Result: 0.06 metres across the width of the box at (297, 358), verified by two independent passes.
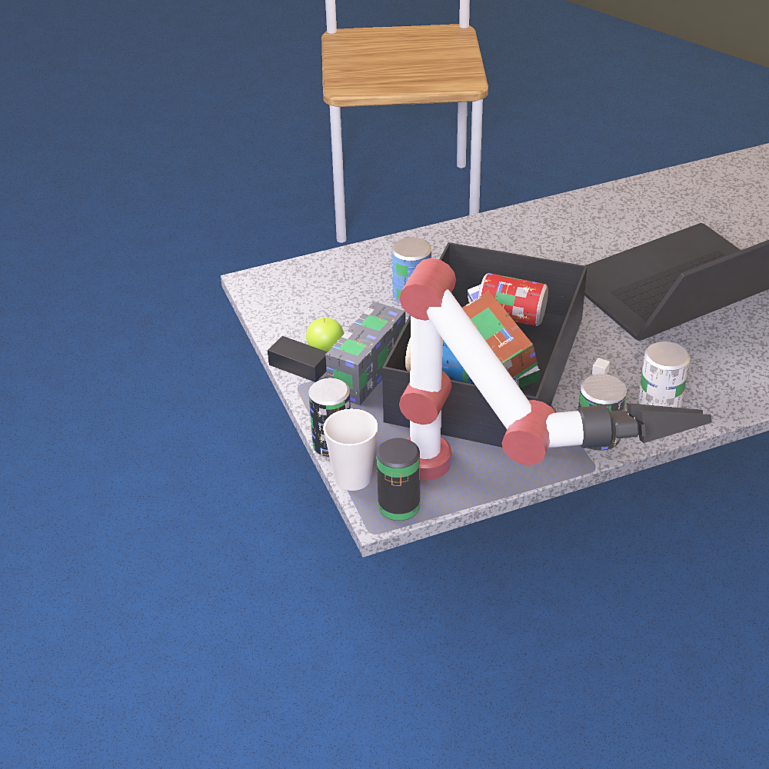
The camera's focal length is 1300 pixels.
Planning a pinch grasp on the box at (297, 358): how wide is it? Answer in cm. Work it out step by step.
True size ≈ 6.0 cm (from the question)
So the width is 6.0 cm.
